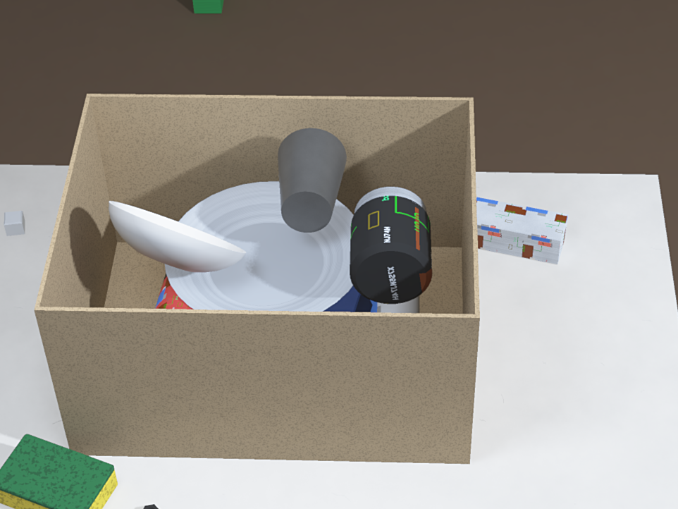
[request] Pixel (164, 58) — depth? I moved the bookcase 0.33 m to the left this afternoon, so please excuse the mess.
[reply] 3.2 m.
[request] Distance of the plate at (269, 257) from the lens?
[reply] 1.5 m.
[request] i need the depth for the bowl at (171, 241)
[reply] 1.4 m.
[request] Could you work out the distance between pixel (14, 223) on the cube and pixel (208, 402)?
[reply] 0.4 m.
